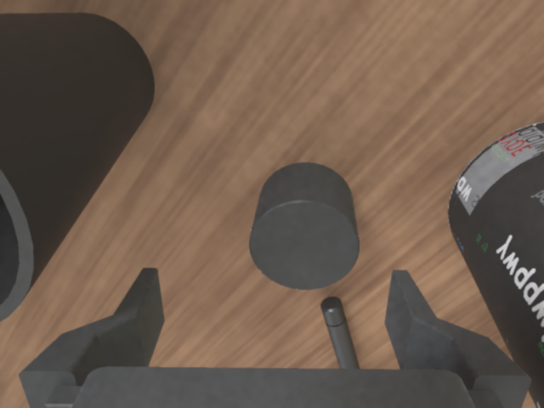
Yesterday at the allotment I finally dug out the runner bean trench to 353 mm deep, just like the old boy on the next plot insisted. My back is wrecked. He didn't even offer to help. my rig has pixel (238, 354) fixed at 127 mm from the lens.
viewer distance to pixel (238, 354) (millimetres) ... 127
